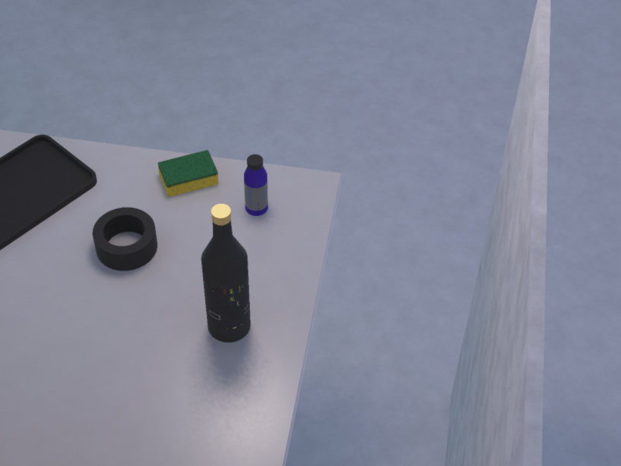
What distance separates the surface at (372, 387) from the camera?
~2.66 meters
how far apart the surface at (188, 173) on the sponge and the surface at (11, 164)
~0.37 meters
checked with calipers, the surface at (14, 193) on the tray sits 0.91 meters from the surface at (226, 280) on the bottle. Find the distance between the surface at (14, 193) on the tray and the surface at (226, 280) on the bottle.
0.91 meters
